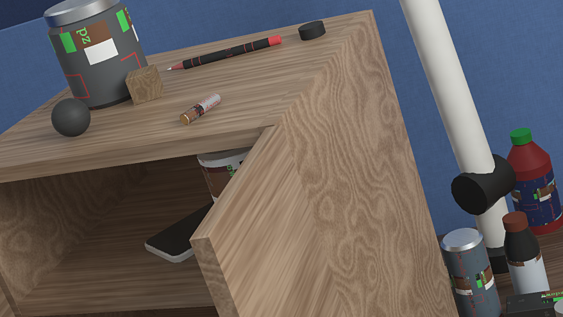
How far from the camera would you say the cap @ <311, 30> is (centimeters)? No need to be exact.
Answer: 92 cm.
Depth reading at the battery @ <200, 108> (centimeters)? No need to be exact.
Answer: 80 cm.
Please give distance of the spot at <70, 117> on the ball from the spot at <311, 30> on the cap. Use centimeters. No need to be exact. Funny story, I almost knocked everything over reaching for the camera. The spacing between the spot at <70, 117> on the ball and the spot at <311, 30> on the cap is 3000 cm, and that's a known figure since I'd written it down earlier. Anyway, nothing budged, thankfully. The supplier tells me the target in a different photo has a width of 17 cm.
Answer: That 3000 cm doesn't fit this picture. I'd estimate 25 cm.
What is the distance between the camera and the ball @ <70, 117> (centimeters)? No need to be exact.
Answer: 84 cm.
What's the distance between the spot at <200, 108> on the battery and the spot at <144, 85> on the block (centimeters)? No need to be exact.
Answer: 12 cm.
